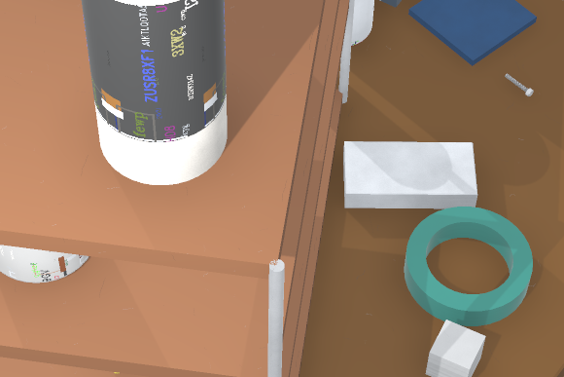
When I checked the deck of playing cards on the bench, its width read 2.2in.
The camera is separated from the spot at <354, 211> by 54.4in.
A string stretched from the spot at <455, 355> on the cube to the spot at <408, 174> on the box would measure 7.8in.
